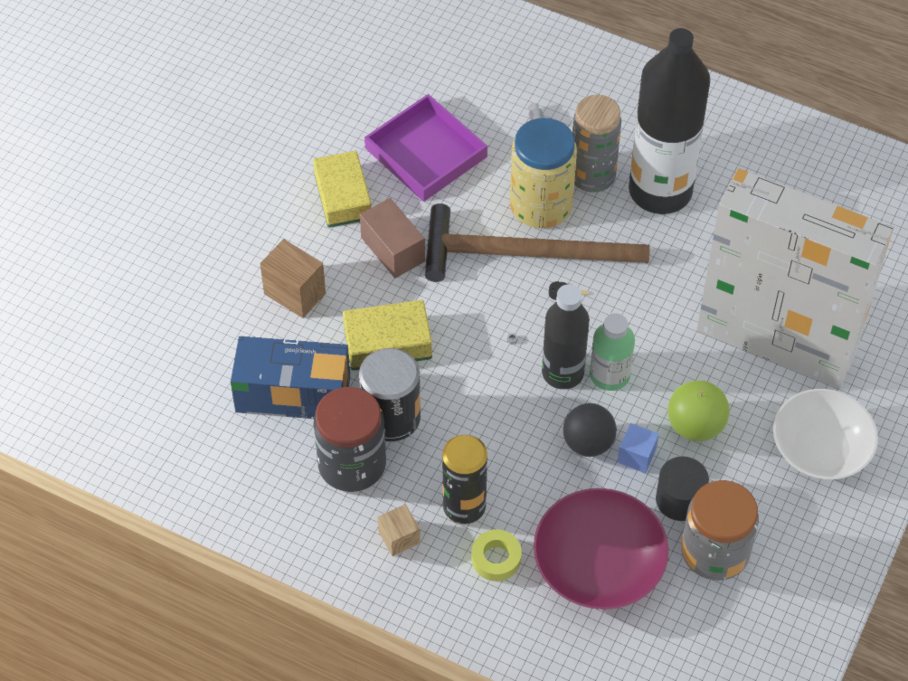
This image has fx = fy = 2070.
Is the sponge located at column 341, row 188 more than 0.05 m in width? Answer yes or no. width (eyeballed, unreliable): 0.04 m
yes
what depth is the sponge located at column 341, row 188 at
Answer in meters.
2.77 m
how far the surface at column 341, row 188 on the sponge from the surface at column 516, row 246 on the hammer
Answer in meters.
0.25 m
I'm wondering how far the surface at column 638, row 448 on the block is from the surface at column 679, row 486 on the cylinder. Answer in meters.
0.08 m
